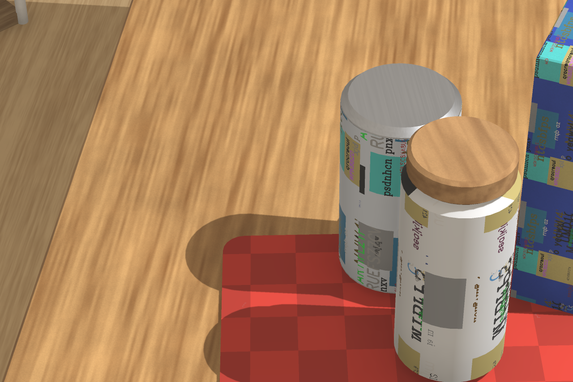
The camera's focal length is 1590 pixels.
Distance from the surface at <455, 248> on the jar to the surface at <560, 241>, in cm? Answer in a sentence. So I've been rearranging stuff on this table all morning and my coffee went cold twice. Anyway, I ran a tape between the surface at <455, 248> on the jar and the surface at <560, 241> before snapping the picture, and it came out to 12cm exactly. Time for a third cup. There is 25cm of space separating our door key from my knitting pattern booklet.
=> No need to estimate: it's 12cm.
